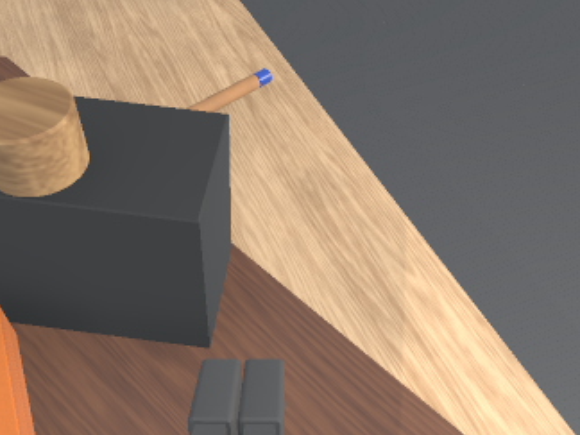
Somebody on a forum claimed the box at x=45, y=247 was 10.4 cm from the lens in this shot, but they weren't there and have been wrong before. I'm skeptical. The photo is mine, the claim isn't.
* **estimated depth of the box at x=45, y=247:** 22.2 cm.
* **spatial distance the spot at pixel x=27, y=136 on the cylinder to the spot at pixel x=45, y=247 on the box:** 5.6 cm.
